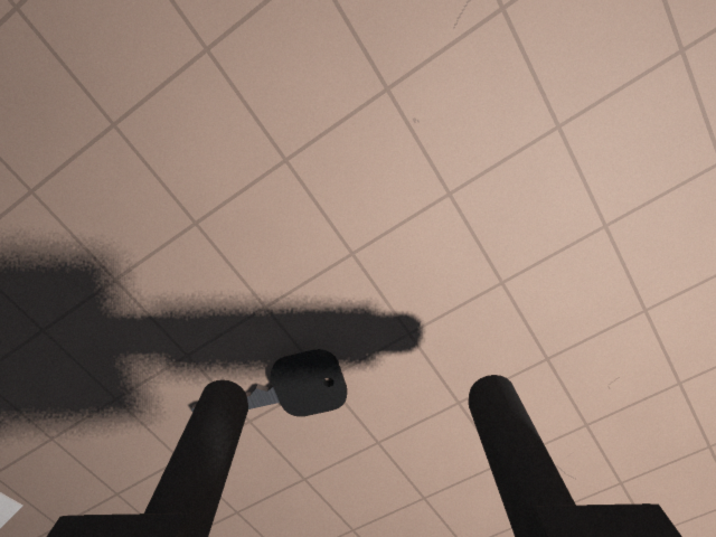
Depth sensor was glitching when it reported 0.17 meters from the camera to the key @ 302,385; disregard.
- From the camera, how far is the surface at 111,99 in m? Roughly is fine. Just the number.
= 0.13
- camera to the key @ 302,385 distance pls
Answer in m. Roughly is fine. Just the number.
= 0.16
